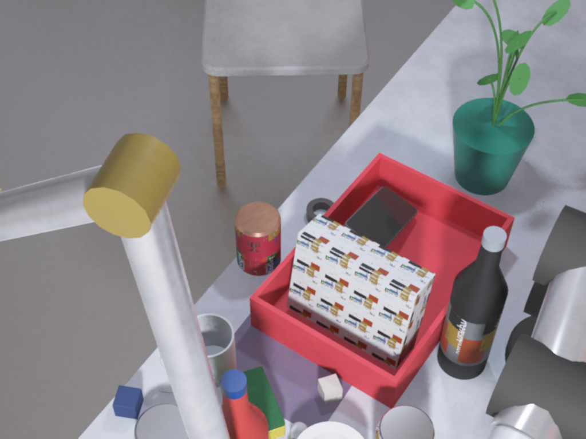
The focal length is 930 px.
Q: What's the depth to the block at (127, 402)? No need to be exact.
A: 135 cm or so.
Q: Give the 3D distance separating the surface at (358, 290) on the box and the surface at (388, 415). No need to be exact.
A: It comes to 19 cm.
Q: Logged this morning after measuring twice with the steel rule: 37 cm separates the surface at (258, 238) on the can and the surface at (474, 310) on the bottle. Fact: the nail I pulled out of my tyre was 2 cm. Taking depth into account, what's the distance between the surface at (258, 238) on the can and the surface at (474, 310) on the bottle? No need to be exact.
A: I get 37 cm.
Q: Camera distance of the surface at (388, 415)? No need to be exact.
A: The depth is 128 cm.
